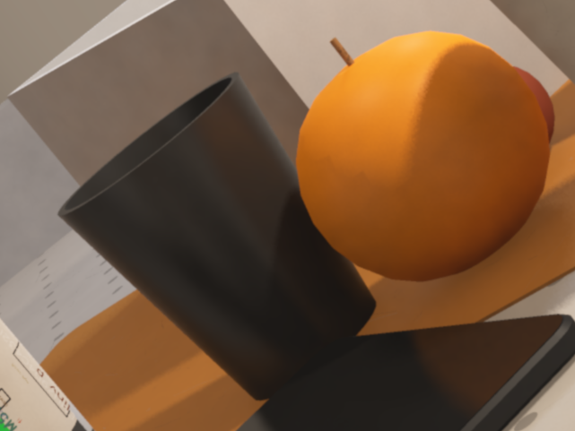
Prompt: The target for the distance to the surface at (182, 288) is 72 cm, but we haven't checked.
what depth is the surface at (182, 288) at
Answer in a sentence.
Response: Measured from the camera, the surface at (182, 288) is 65.7 cm away.

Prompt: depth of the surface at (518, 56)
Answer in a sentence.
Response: The camera is separated from the surface at (518, 56) by 77.2 cm.

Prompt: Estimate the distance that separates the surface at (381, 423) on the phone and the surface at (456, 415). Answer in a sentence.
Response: Going straight from the surface at (381, 423) on the phone to the surface at (456, 415) covers 4 cm.

